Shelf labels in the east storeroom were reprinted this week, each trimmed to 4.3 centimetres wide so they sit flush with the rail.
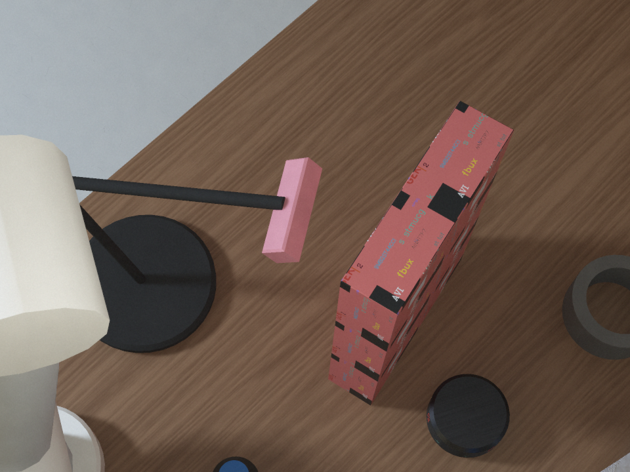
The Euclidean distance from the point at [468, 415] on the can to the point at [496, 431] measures 3.3 centimetres.
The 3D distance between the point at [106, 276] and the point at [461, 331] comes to 40.3 centimetres.
